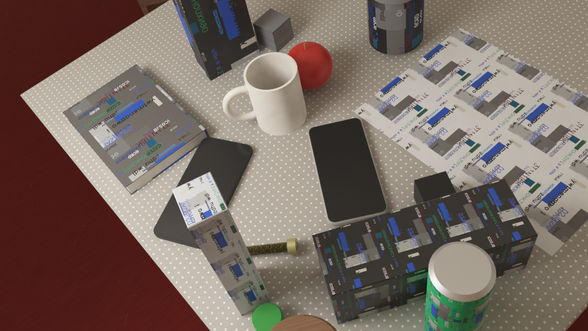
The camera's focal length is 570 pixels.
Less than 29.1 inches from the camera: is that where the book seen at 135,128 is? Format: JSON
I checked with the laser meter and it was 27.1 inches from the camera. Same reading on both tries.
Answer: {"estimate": true}
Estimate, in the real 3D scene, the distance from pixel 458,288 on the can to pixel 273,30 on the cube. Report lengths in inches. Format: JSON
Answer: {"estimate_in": 17.3}
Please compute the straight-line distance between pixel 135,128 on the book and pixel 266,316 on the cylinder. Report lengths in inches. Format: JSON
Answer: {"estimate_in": 11.8}
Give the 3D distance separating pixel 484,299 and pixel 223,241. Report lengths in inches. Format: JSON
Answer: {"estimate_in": 7.8}
